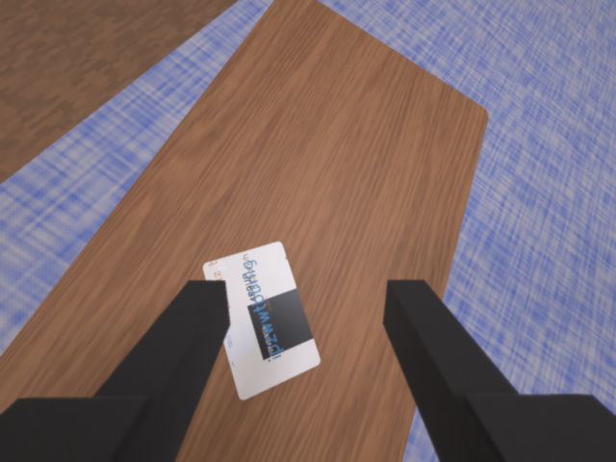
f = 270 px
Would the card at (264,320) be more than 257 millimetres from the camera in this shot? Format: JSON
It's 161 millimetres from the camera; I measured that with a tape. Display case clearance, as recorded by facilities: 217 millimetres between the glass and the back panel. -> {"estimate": false}
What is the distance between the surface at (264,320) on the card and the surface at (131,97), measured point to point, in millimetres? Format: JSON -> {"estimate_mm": 168}
